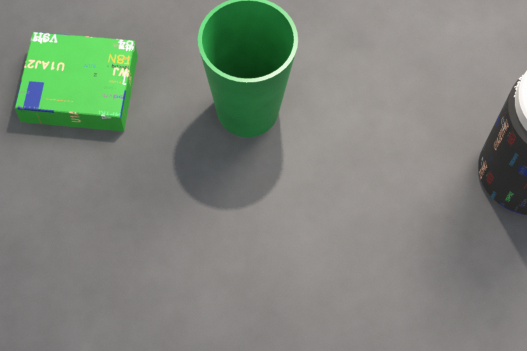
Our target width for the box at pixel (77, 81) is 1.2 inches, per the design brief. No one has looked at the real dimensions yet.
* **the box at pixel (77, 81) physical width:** 3.6 inches
